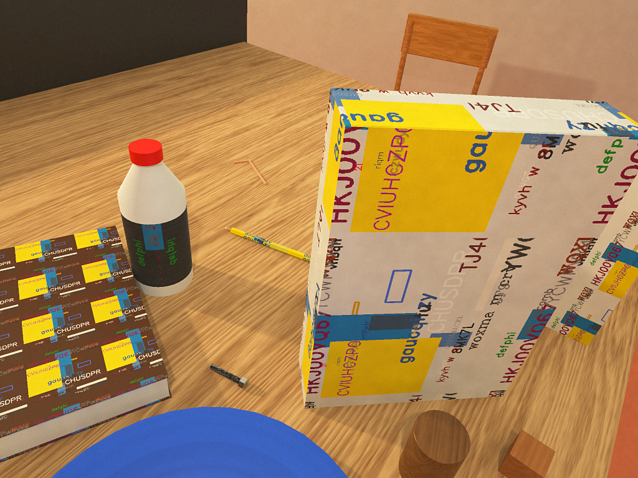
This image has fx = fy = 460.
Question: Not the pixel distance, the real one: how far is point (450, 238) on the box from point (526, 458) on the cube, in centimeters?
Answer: about 20.8 cm

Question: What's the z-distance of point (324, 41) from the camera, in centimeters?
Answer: about 297.9 cm

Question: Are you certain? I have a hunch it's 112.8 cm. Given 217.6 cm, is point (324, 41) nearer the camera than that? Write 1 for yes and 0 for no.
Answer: 0

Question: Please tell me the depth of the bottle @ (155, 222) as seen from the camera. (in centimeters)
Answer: about 45.5 cm

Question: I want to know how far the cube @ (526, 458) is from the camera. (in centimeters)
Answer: about 38 cm

